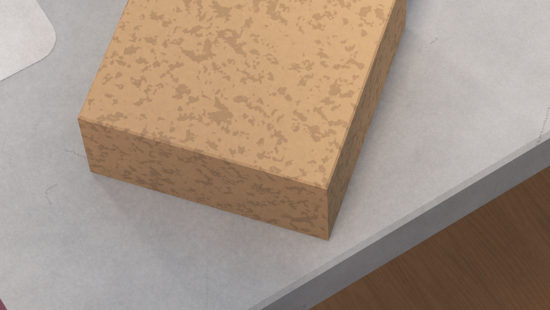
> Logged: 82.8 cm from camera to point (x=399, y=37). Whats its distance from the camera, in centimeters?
82.8
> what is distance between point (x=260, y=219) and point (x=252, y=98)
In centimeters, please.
5.1
